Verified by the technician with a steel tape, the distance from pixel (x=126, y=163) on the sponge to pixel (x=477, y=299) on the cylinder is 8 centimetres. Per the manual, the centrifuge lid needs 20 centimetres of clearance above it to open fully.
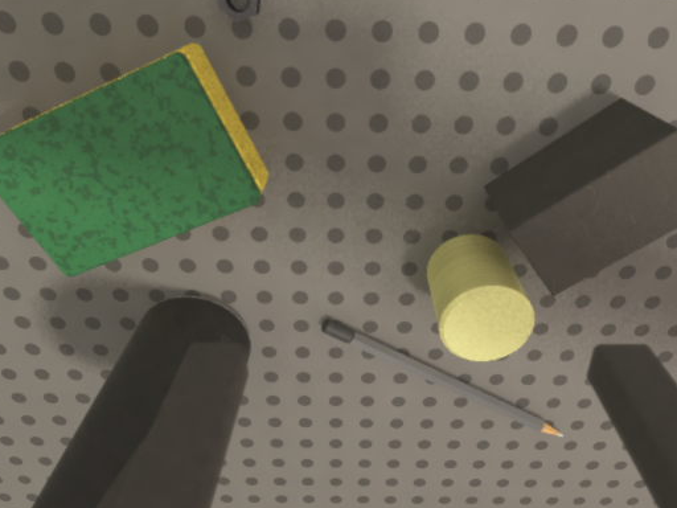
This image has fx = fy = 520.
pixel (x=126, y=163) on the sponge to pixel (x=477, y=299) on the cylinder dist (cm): 8
